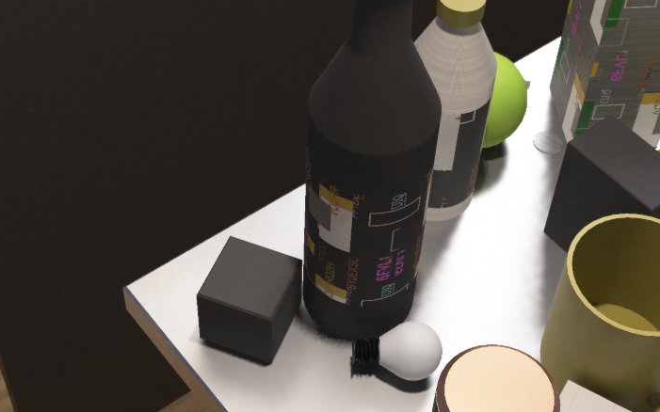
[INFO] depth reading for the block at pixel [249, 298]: 74.9 cm.
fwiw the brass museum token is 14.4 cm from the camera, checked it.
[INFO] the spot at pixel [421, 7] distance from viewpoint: 145.3 cm.
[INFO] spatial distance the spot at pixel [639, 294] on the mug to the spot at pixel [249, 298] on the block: 26.1 cm.
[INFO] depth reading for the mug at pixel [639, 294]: 79.4 cm.
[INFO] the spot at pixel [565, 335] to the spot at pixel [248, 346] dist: 20.2 cm.
